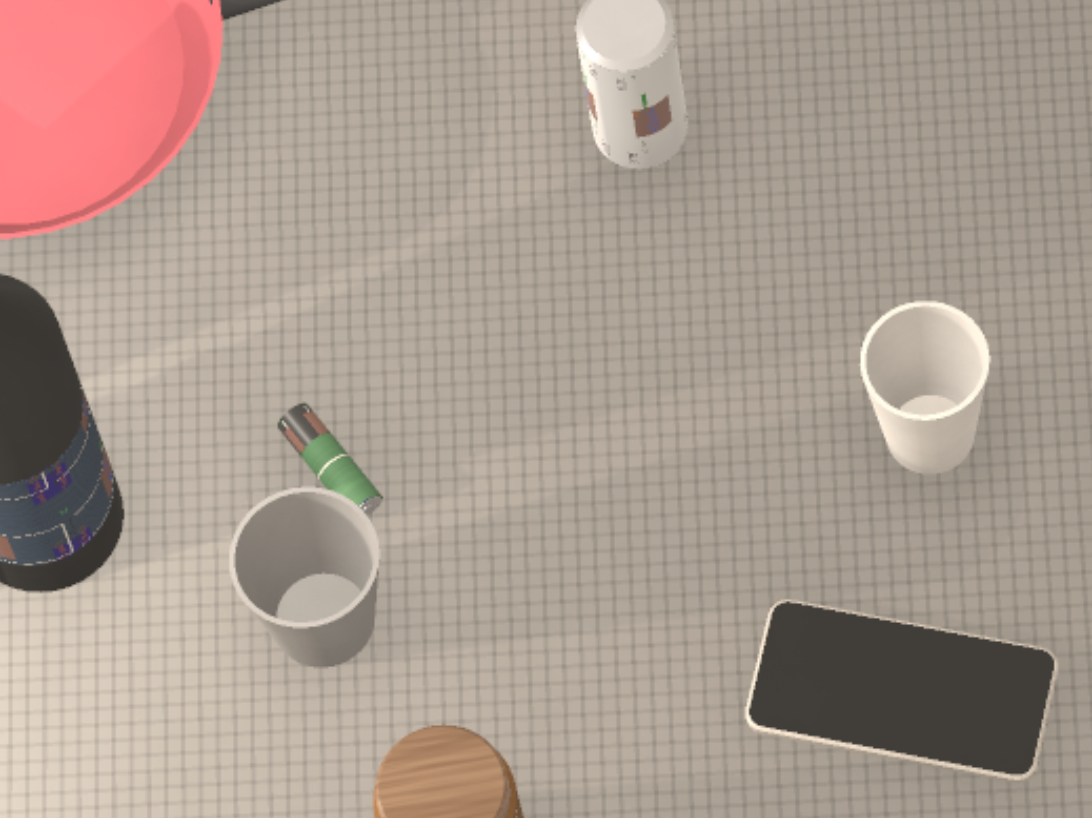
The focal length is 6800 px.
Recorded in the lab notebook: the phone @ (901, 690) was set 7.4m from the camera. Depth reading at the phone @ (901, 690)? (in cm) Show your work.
Depth = 740.0 cm, as given
No estimate is needed, so the answer is 740.0 cm.
